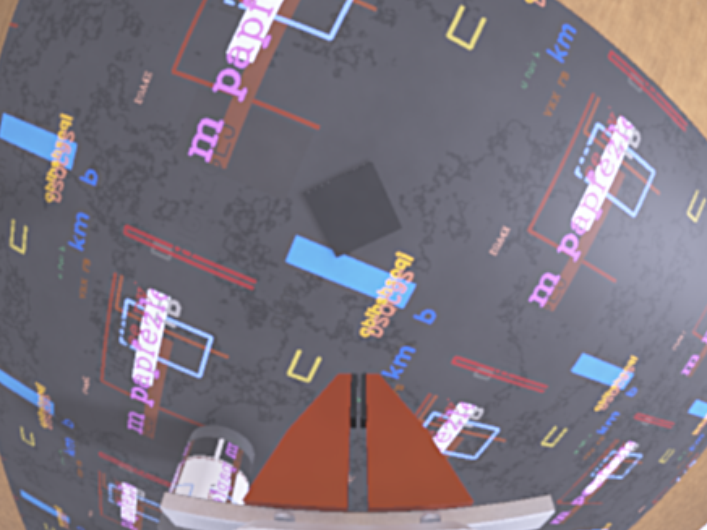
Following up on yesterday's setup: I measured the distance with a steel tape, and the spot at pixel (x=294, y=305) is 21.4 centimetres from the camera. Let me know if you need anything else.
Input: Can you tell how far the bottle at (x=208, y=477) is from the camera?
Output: 20.1 centimetres
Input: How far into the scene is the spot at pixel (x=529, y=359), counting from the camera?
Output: 23.6 centimetres
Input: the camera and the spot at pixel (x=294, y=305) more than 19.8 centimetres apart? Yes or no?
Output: Yes
